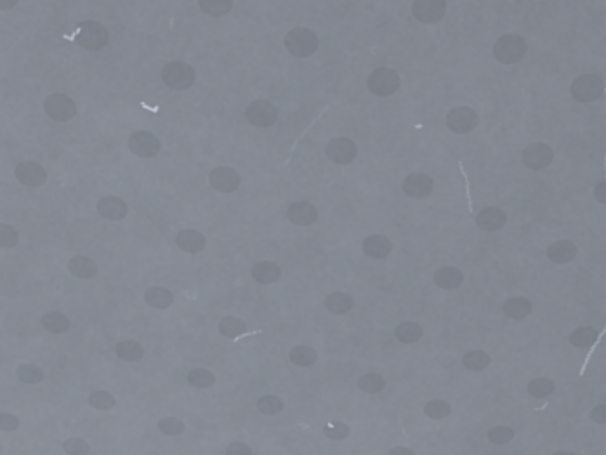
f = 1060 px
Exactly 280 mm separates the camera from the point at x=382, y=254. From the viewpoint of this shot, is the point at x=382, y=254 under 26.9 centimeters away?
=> no
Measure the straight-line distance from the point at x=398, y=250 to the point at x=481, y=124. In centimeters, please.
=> 4.3
